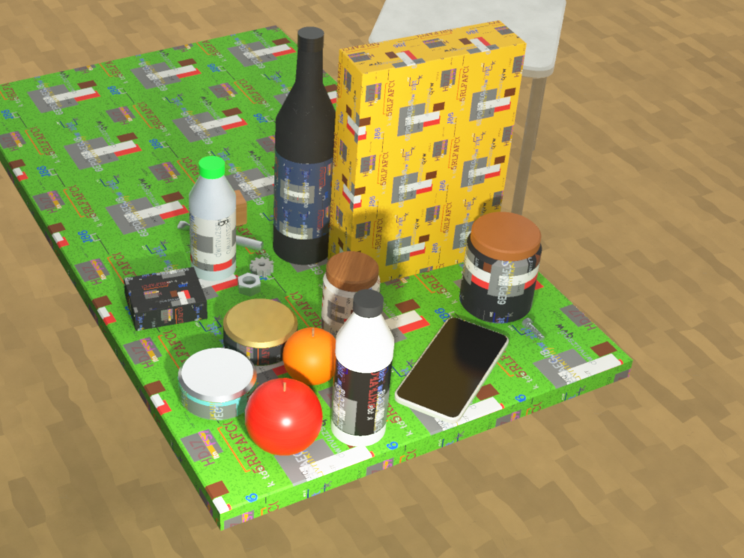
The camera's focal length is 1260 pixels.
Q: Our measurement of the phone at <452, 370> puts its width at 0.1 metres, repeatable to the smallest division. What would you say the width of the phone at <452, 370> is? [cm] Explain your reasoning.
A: True size = 10.0 cm (from the question)
So the width is 10.0 cm.
